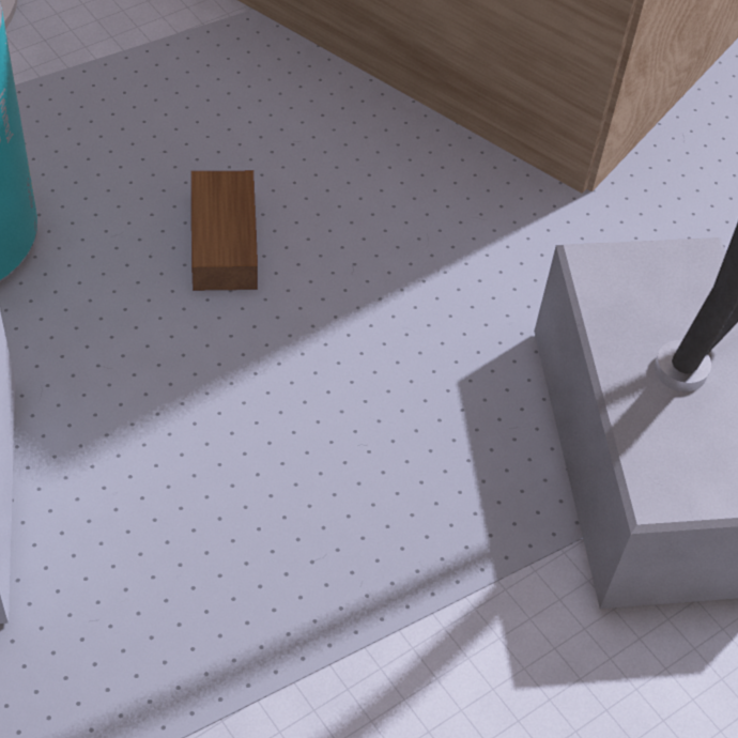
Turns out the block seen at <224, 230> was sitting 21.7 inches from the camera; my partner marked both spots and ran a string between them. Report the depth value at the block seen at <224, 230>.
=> 21.7 inches.
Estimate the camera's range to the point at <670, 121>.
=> The camera is 24.6 inches from the point at <670, 121>.
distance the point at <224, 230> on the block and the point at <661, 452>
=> I get 7.6 inches.
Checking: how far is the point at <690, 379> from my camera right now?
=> It's 18.4 inches away.
